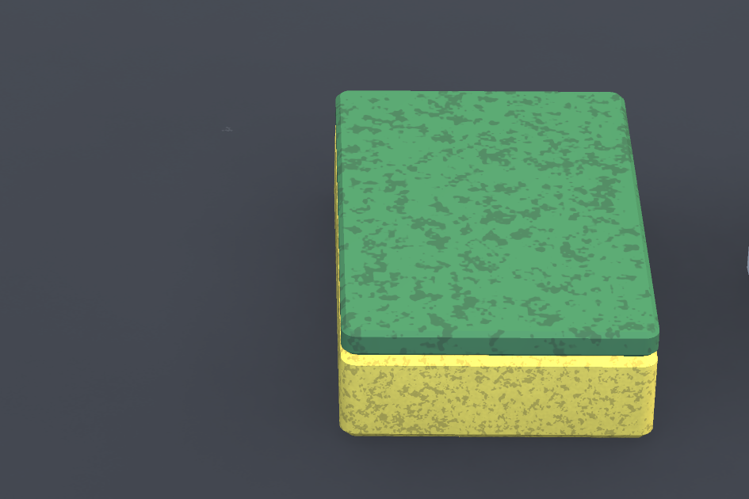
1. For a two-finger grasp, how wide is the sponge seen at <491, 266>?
roughly 6.6 cm
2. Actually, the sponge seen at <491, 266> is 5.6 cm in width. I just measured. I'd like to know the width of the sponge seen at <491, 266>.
5.6 cm
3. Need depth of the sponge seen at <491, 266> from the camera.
roughly 67.9 cm
